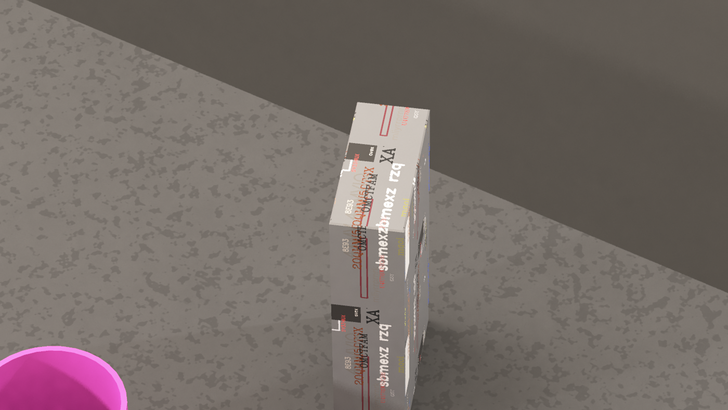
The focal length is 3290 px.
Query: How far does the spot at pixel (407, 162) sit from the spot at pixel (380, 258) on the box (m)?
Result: 0.05 metres.
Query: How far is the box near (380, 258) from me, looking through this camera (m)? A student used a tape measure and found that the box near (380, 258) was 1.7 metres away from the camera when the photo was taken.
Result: 1.7 metres.
